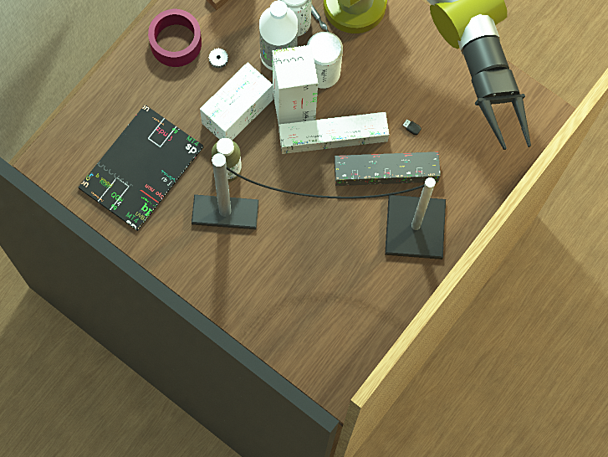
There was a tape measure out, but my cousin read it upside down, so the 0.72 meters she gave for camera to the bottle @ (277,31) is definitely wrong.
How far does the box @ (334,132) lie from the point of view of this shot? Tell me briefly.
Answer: The camera is 2.68 meters from the box @ (334,132).
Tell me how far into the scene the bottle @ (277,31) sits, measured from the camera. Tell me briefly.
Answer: Maybe 2.59 meters.
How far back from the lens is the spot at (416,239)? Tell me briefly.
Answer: About 2.65 meters from the camera.
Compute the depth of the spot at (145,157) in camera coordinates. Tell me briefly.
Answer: The spot at (145,157) sits about 2.69 meters away.
